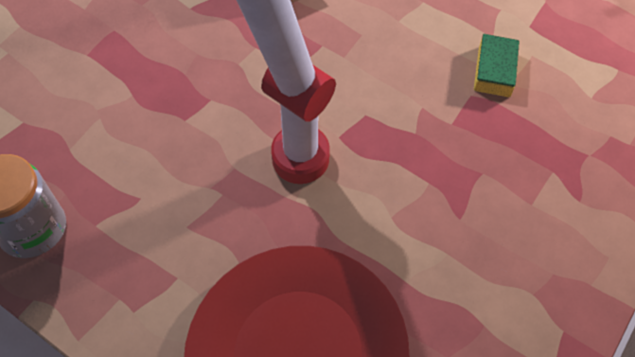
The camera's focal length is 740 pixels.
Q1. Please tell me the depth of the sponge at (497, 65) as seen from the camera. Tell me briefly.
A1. Depth: 1.096 metres.

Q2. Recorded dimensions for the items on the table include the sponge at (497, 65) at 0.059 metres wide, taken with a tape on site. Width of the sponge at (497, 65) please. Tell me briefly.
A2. 0.059 metres

